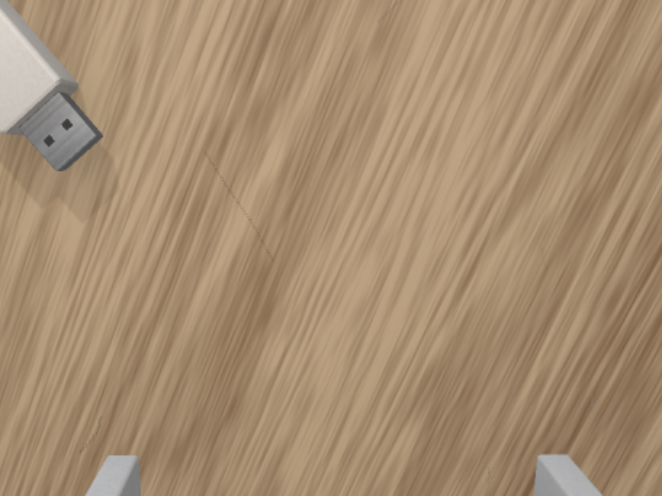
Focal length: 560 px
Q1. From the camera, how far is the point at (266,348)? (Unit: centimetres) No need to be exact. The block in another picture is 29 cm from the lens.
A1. 13 cm

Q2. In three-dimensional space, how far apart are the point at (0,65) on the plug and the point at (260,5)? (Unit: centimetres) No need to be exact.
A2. 6 cm

